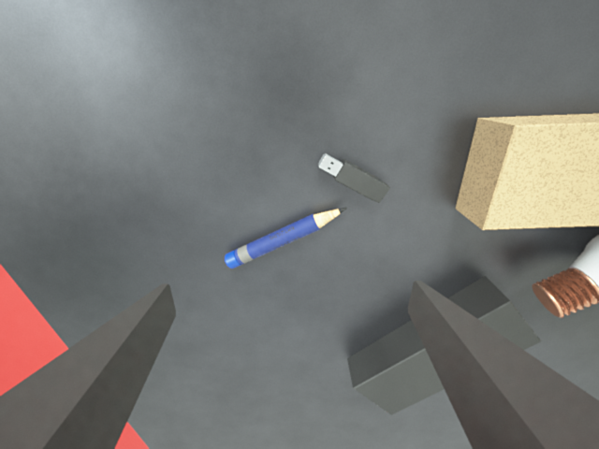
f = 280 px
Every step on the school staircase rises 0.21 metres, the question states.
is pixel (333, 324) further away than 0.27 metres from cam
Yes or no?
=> no
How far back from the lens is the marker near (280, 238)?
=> about 0.181 metres
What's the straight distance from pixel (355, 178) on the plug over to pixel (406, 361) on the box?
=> about 0.15 metres
